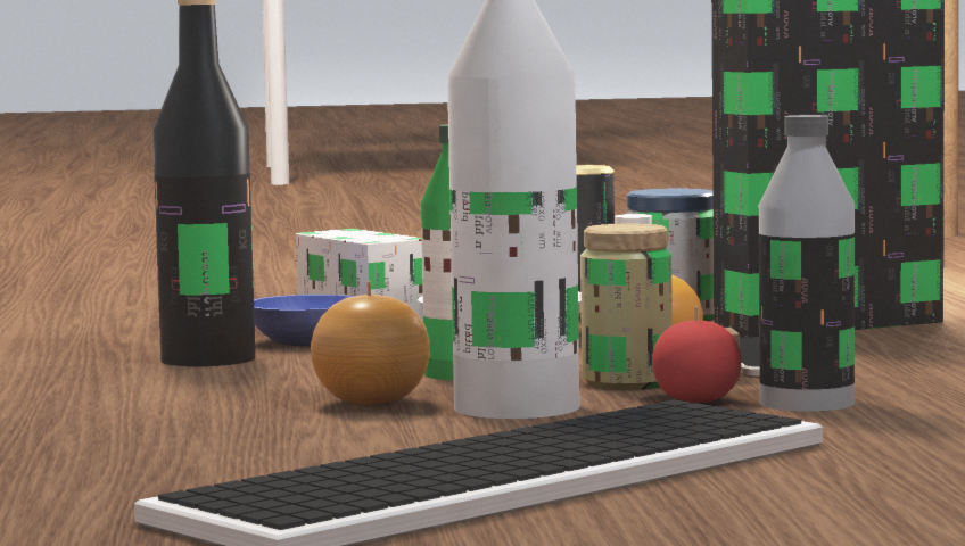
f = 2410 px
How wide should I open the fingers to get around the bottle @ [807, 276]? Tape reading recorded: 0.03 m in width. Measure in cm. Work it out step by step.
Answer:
True span = 3.0 cm (as stated)
There's nothing to calculate: the width is 3.0 cm.
